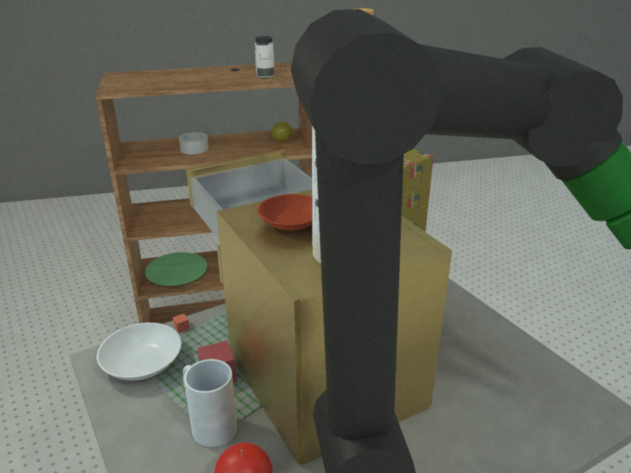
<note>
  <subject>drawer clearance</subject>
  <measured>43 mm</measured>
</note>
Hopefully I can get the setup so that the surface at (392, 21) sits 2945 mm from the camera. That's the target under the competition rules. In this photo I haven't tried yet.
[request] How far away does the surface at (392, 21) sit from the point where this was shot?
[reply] About 3609 mm
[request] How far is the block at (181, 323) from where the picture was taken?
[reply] About 1111 mm
